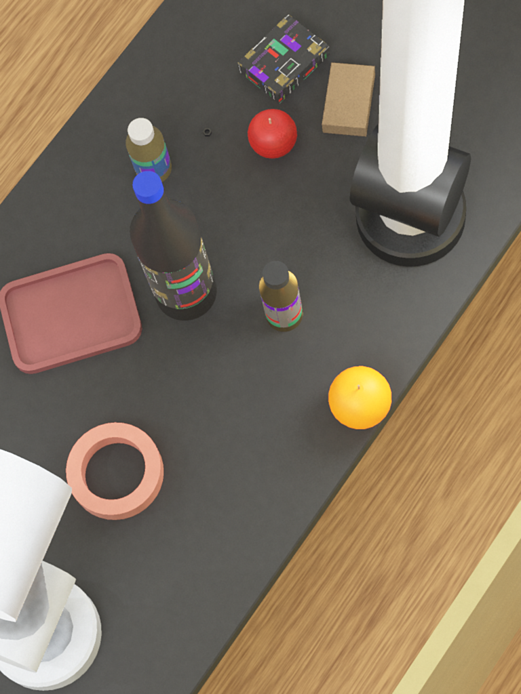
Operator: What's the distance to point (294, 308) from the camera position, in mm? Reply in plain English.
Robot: Roughly 1857 millimetres.
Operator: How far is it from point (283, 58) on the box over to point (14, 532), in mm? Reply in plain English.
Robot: ~1037 millimetres
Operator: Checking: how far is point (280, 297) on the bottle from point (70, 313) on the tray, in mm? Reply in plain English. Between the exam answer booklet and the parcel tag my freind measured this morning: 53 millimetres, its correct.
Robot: About 286 millimetres, straight-line.
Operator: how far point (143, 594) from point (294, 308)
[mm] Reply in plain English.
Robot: It's about 374 millimetres.
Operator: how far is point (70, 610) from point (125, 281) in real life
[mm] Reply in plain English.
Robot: ~412 millimetres
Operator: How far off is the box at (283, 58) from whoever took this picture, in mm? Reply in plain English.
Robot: The box at (283, 58) sits about 2010 millimetres away.
